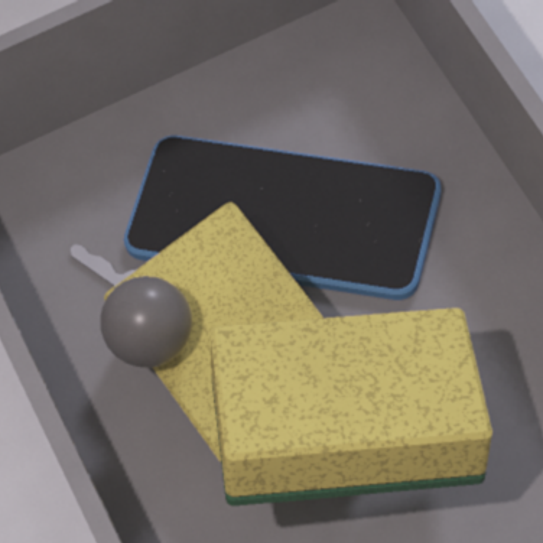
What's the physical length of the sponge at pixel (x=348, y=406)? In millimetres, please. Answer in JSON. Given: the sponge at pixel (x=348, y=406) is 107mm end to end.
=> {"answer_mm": 107}
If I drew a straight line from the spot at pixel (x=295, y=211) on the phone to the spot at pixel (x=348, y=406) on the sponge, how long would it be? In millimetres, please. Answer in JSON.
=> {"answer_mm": 172}
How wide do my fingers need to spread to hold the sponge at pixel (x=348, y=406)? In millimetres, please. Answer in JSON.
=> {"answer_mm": 75}
